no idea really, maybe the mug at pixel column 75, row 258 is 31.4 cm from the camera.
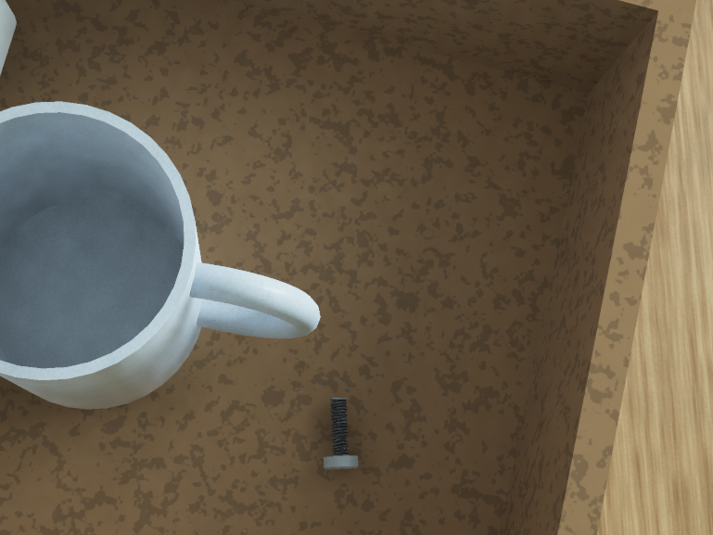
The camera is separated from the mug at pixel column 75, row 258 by 38.9 cm.
